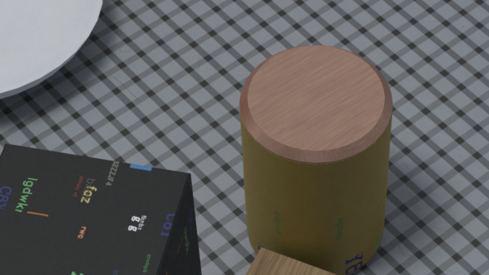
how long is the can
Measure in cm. About 11.2 centimeters.
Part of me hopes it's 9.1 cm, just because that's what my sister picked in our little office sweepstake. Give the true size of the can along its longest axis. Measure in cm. About 11.2 centimeters.
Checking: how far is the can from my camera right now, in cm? About 67.2 centimeters.
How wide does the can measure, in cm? About 7.2 centimeters.
